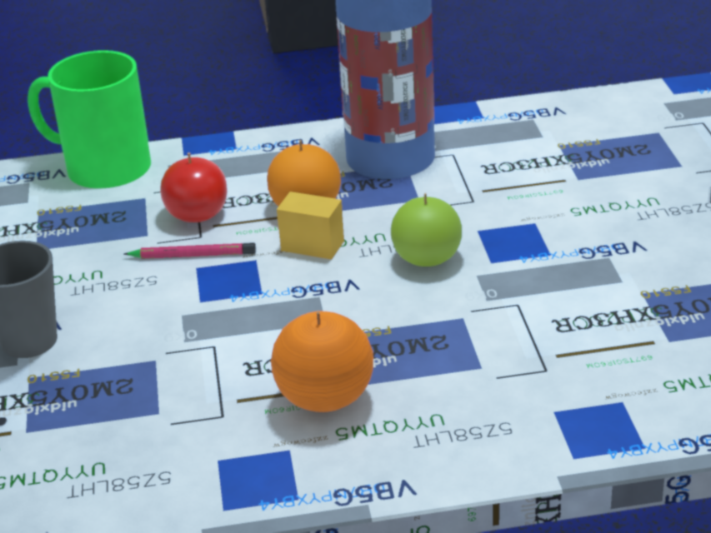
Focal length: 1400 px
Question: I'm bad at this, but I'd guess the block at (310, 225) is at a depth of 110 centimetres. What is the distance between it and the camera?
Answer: 123.1 centimetres

